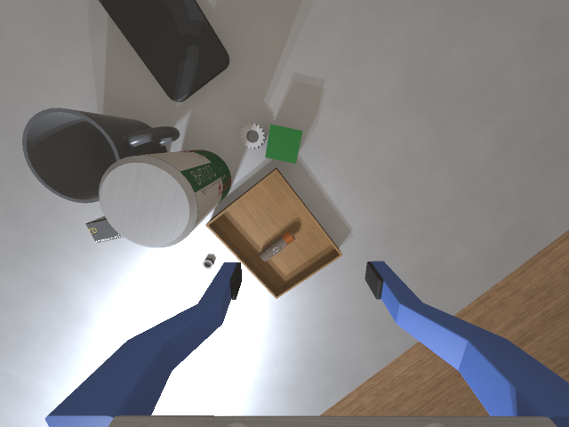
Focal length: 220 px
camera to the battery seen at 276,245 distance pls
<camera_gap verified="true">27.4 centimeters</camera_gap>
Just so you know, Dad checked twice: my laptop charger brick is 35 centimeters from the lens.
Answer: 27.4 centimeters
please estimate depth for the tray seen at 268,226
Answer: approximately 28 centimeters
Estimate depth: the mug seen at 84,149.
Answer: approximately 22.3 centimeters
